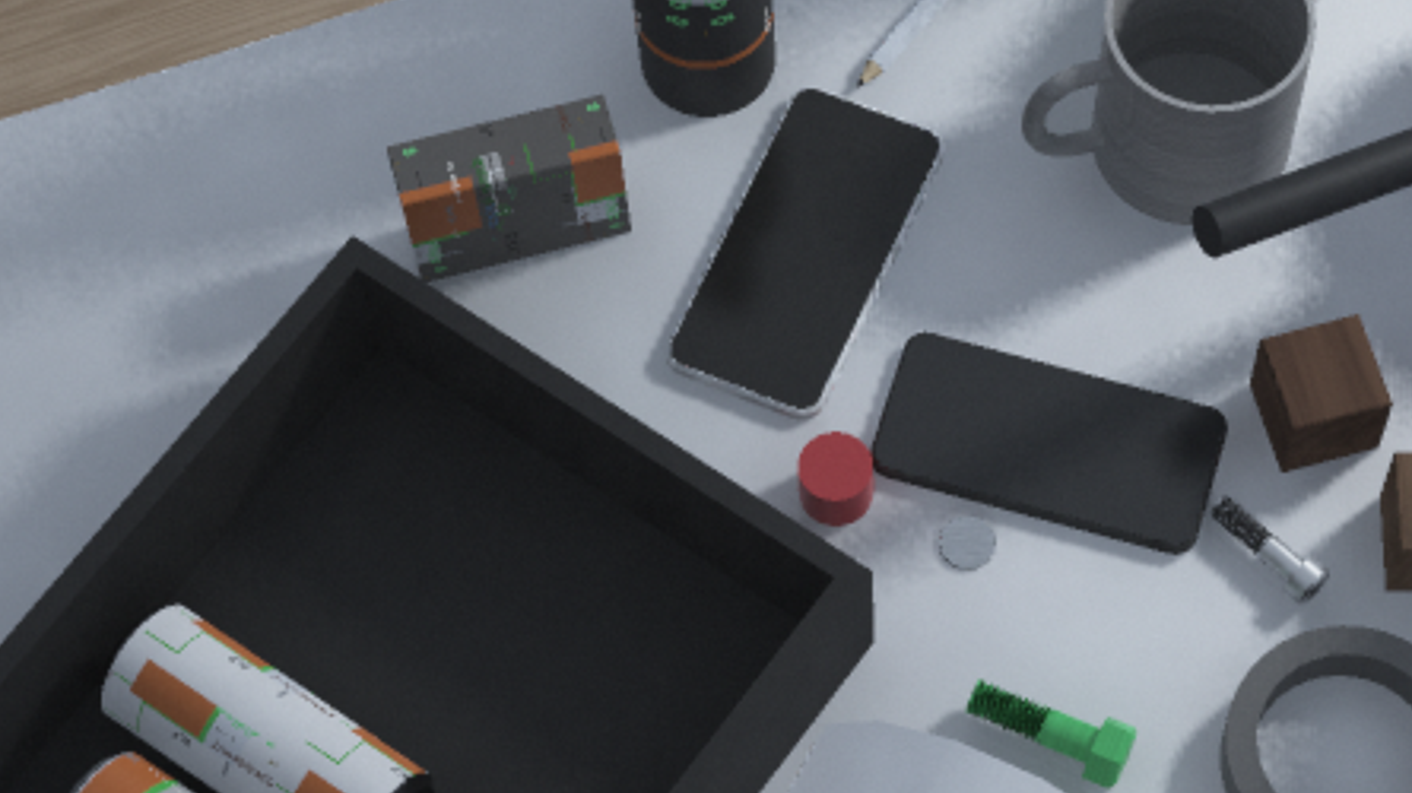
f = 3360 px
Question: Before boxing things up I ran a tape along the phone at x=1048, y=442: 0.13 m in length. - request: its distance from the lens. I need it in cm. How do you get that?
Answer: Physical span = 13.0 cm (as stated)
Opposite edges: (890, 399), (1209, 485)
Span in pixels = sqrt((1209 - 890)**2 + (485 - 399)**2) = 330 px
Depth = focal length * physical span / span in pixels = 3360 * 13.0 / 330 = 132.4 cm
